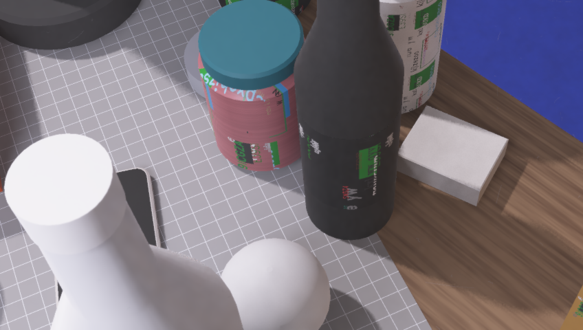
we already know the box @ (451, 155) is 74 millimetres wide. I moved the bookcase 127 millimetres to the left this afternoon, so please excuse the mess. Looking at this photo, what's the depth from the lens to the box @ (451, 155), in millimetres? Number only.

668

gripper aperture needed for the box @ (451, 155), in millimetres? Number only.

74

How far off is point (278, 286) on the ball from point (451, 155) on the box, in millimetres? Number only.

196

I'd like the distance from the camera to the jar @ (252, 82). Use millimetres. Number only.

600

